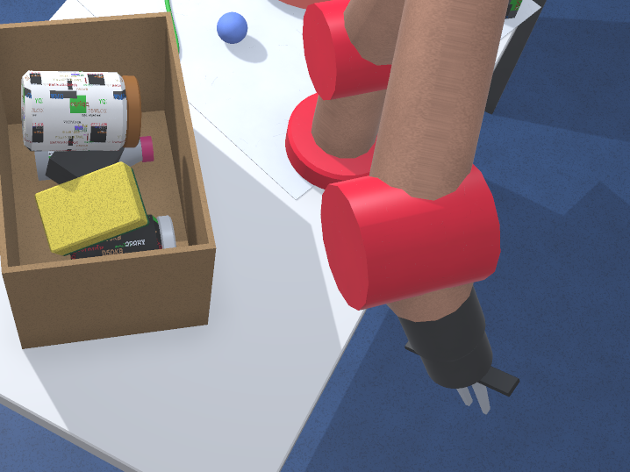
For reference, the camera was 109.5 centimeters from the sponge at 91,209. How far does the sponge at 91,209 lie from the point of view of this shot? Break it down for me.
Depth ≈ 109.5 cm (as stated)
Answer: 109.5 cm
